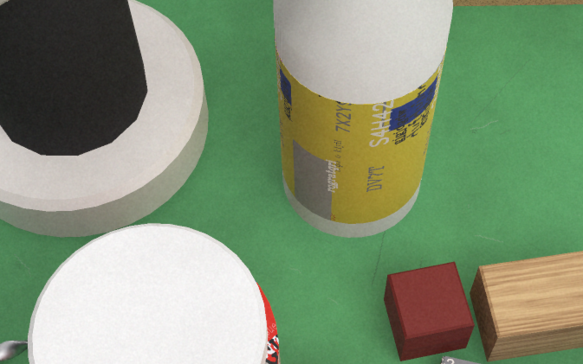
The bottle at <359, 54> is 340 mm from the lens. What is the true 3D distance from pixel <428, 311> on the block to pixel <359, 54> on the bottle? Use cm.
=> approx. 12 cm
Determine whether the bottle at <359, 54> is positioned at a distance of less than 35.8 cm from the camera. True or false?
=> true
